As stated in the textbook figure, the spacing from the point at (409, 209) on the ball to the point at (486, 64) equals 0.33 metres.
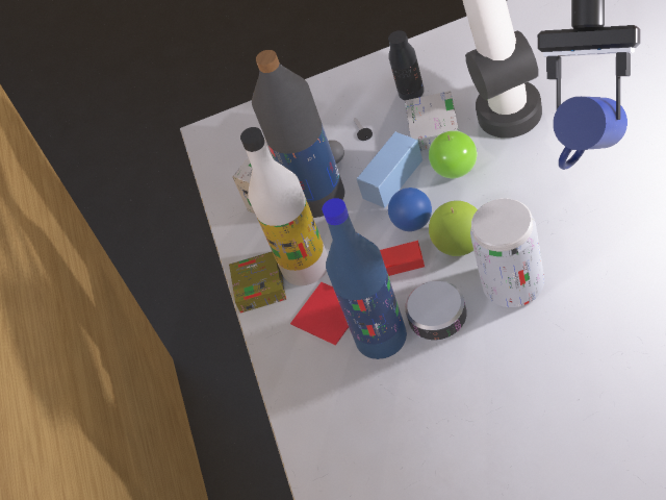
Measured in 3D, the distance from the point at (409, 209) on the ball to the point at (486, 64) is 0.33 metres.
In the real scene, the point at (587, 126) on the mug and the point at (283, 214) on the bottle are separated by 0.59 metres, point to point.
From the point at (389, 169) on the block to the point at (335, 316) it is 0.33 metres.
